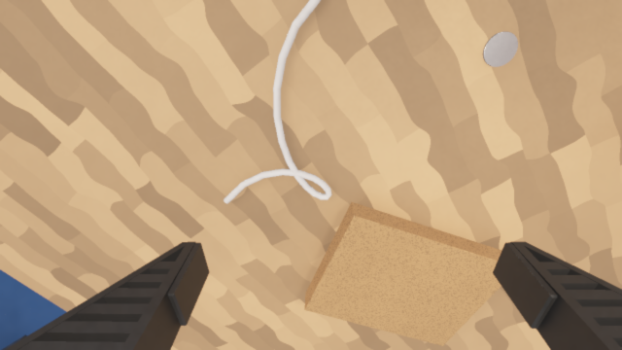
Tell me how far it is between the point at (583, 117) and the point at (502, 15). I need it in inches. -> 4.3 inches
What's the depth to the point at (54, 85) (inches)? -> 8.6 inches
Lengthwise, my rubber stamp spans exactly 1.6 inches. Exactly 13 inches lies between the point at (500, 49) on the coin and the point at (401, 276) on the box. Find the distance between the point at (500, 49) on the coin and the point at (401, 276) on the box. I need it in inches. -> 13 inches
